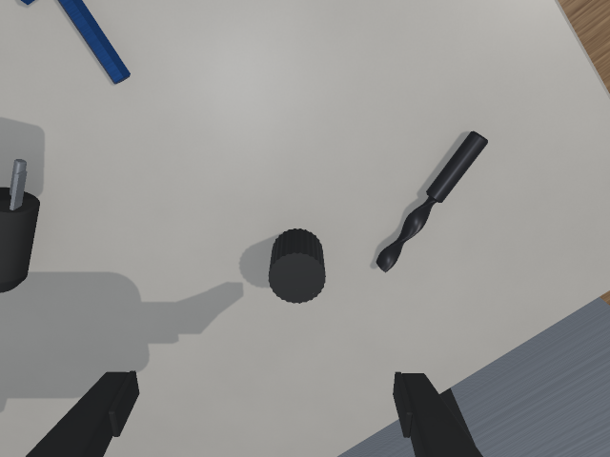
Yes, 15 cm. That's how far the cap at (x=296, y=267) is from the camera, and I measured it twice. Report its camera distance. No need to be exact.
15 cm.
